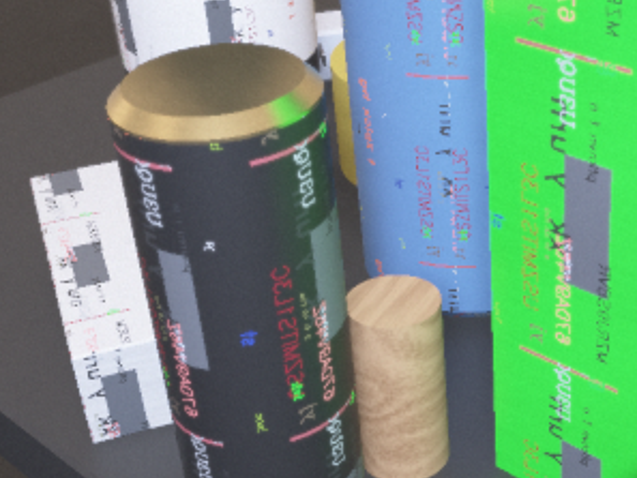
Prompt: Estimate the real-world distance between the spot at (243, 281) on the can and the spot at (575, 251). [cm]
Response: 8.4

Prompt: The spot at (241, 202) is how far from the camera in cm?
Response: 30.1

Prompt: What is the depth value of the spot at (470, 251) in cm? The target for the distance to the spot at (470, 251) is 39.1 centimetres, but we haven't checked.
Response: 43

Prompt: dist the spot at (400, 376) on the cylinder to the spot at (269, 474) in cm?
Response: 4.7

